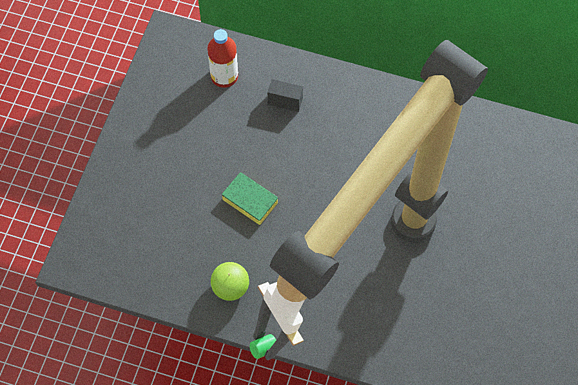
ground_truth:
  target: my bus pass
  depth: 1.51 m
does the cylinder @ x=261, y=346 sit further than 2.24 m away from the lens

no

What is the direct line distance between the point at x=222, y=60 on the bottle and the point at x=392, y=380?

Around 0.82 m.

